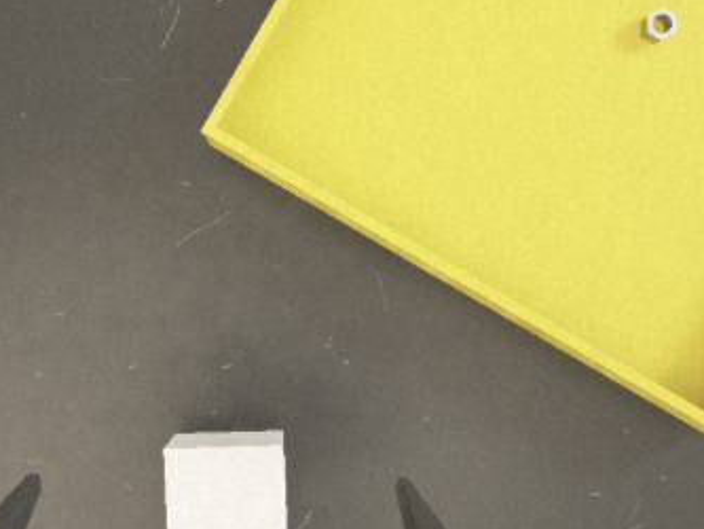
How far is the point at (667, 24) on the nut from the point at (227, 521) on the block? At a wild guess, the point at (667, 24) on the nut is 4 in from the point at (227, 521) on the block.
9 in

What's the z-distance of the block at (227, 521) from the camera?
8.3 in

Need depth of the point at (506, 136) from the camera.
9.4 in

